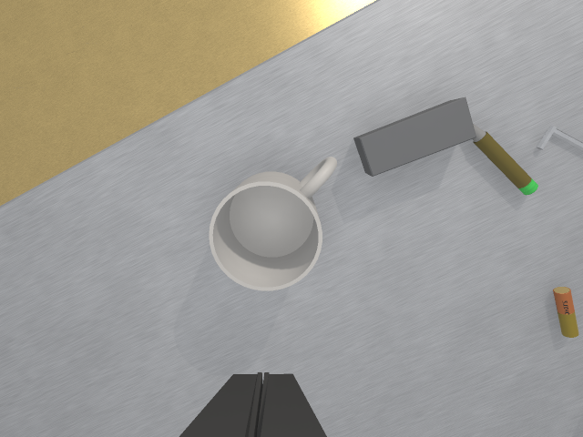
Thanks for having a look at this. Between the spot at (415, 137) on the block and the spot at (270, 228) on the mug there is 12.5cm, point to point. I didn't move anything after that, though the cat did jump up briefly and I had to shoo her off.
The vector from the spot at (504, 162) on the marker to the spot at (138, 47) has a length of 98.6cm.
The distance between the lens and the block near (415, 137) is 24.7cm.
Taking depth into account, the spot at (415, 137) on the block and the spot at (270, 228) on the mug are 12.5cm apart.
